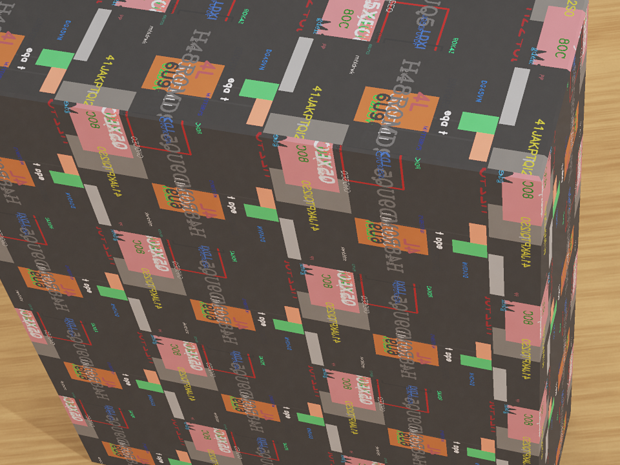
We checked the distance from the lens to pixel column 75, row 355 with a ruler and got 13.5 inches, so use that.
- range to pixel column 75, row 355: 13.5 inches
